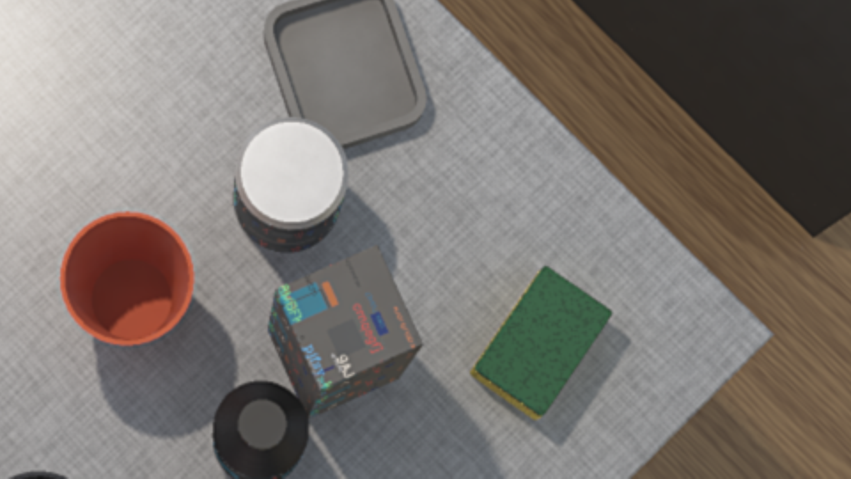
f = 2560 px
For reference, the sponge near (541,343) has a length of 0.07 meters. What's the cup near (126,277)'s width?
around 0.07 meters

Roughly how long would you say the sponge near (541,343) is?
0.07 meters

